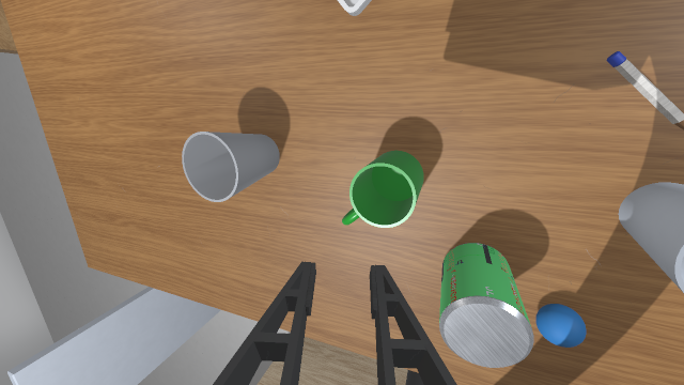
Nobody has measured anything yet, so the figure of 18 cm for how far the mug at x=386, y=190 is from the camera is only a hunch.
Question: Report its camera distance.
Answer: 34.2 cm.

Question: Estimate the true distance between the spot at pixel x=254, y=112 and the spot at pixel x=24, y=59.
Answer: 54.6 cm.

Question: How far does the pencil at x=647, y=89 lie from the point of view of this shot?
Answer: 22.9 cm.

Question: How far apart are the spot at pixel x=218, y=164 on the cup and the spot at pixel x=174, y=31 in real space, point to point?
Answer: 21 cm.

